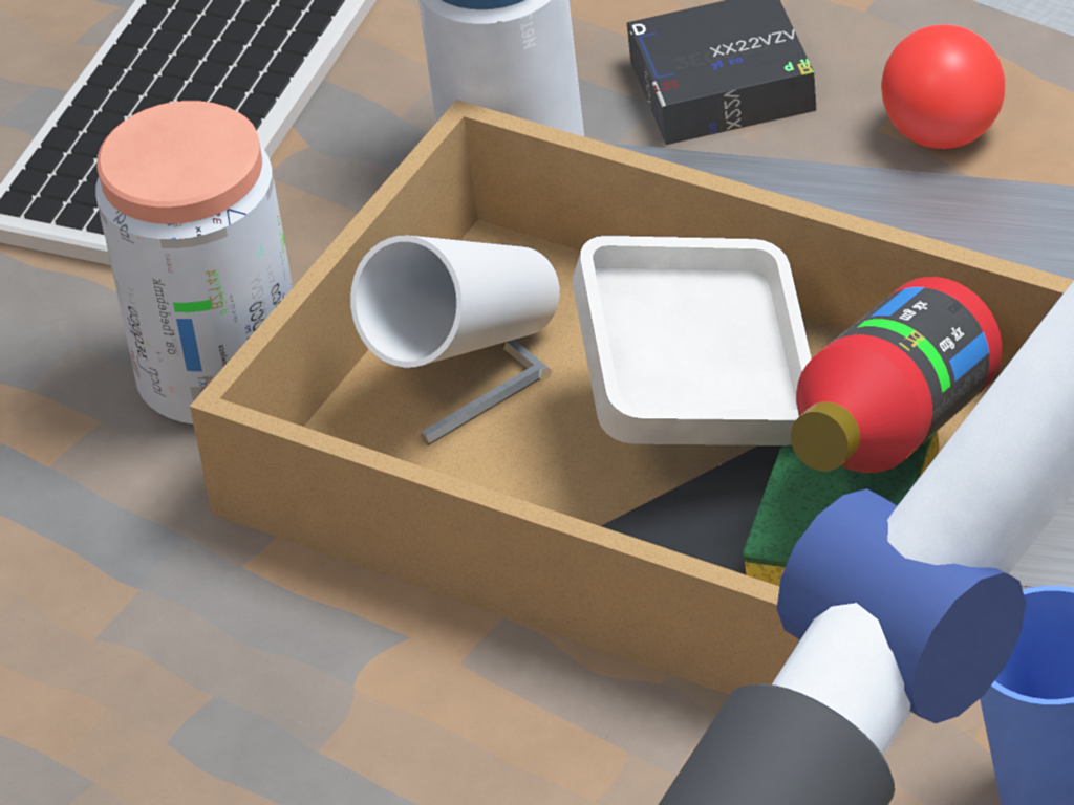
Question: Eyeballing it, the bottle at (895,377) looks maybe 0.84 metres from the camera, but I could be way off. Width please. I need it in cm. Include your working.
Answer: Distance from the camera ≈ 206.9 cm
Endpoints: (849, 328), (934, 432)
Span in the image = √((934 - 849)² + (432 - 328)²) = 134 px
Focal length ≈ 4330 px
Real span = distance from the camera × span in the image / focal length = 206.9 × 134 / 4330 = 6.4 cm
